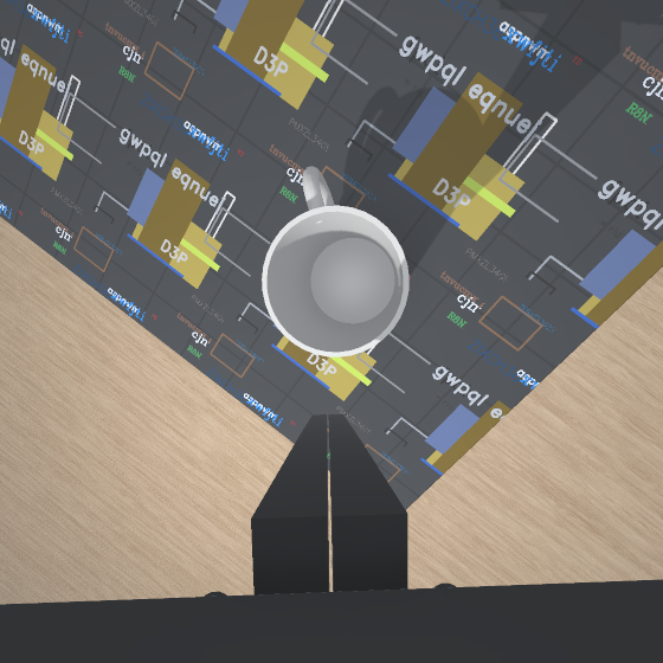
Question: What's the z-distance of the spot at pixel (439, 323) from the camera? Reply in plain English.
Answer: Seen from the camera, the spot at pixel (439, 323) lies at a depth of 251mm.

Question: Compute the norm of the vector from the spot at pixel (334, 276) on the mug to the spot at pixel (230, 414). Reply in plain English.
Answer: From the spot at pixel (334, 276) on the mug to the spot at pixel (230, 414) it is 1092mm.

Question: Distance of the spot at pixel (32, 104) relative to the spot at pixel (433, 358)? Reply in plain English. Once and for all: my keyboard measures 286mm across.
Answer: In the real scene, the spot at pixel (433, 358) and the spot at pixel (32, 104) are separated by 468mm, point to point.

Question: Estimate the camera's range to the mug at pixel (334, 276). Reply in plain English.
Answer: The distance from the camera to the mug at pixel (334, 276) is 256mm.

